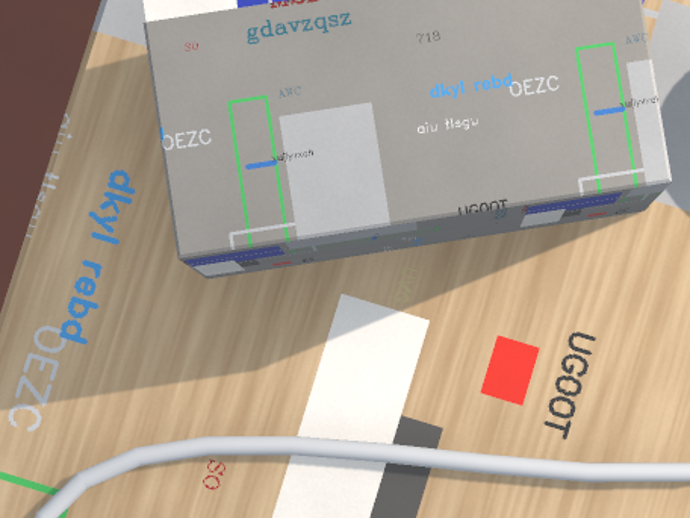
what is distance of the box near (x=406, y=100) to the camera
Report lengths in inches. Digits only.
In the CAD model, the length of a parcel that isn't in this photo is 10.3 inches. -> 22.6
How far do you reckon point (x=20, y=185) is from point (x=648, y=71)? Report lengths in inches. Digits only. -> 41.7
